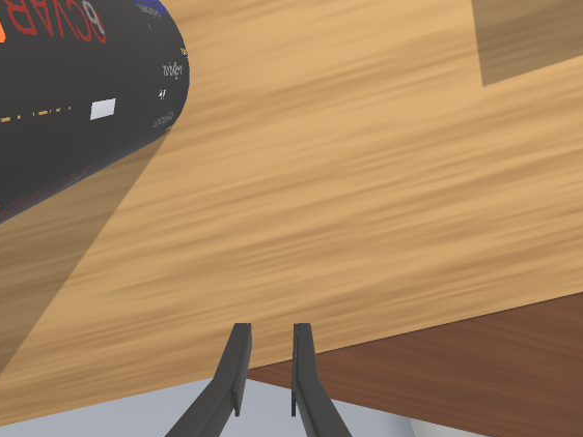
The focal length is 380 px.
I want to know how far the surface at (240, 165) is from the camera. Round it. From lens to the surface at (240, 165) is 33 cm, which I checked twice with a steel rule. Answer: 33 cm
